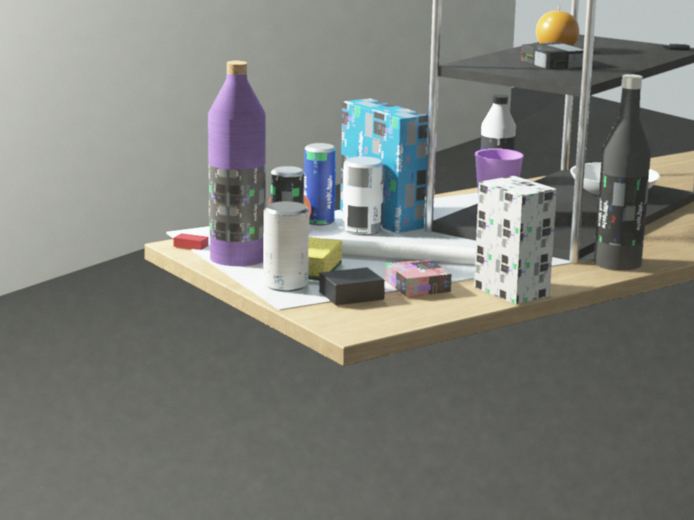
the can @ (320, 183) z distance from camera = 2.45 m
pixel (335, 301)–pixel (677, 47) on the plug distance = 0.9 m
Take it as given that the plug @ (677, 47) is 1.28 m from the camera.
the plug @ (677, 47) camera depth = 1.28 m
